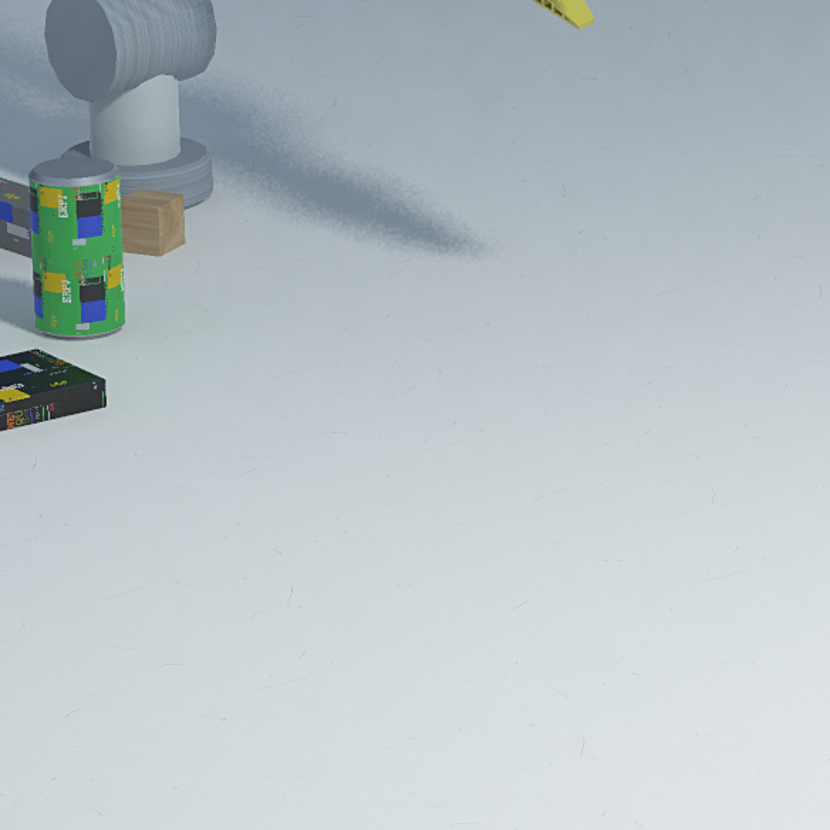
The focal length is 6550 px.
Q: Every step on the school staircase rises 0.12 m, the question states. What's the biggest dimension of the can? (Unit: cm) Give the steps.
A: Distance ≈ 473.7 cm
Edges: (73, 156), (80, 338)
Size in the image = sqrt((80 - 73)^2 + (338 - 156)^2) = 182 px
Actual size = distance * size in the image / focal length = 473.7 * 182 / 6550 = 13.2 cm
